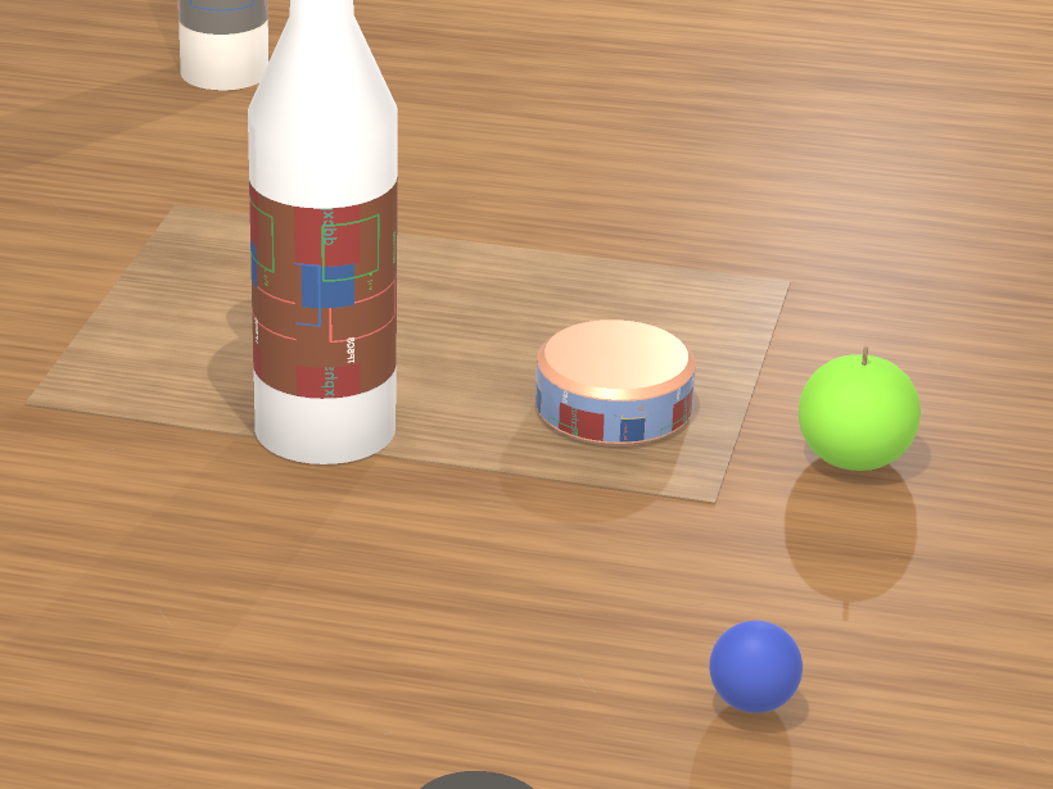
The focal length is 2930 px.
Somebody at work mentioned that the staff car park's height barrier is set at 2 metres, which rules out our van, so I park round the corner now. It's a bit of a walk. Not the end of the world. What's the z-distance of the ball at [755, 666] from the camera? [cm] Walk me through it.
Physical size ≈ 4.2 cm
Endpoints: (709, 667), (801, 667)
Apparent size = 801 - 709 = 92 px
Depth = focal length · physical size / apparent size = 2930 · 4.2 / 92 = 133.8 cm
